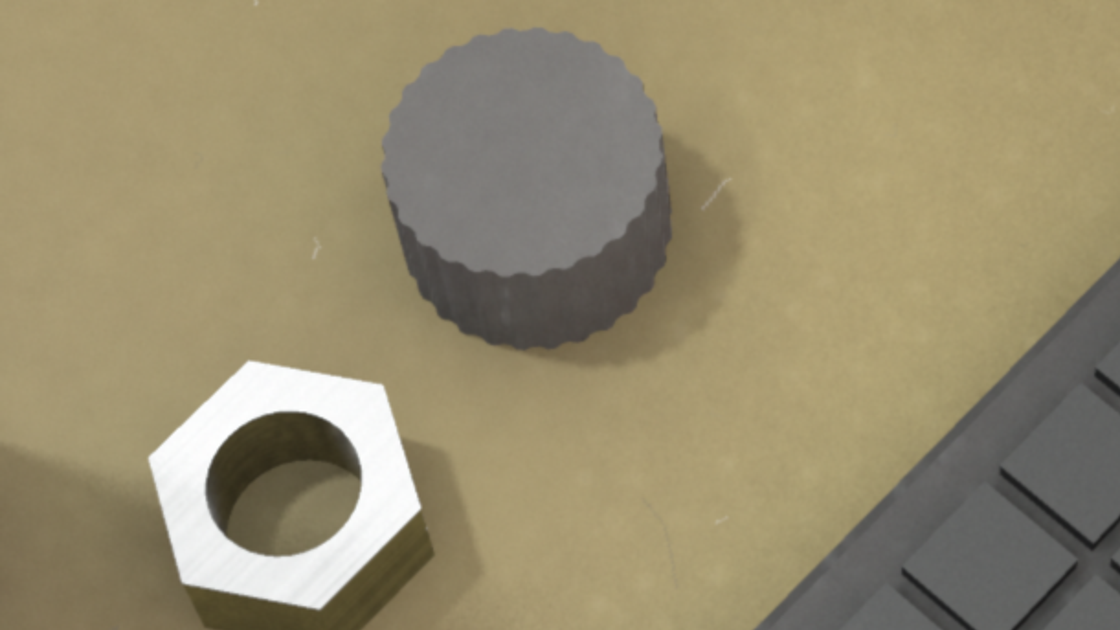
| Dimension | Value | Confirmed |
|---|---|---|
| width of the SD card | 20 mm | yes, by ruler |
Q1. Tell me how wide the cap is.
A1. It's about 37 mm across.

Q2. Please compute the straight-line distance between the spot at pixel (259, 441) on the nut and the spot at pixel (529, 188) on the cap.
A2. Close to 50 mm.

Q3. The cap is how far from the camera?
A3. That's 467 mm.

